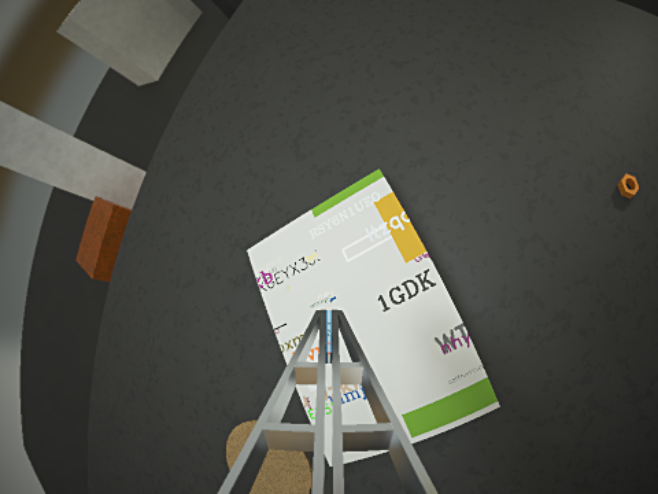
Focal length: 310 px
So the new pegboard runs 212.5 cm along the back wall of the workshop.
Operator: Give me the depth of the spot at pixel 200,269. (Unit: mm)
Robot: The range from the camera to the spot at pixel 200,269 is 312 mm.
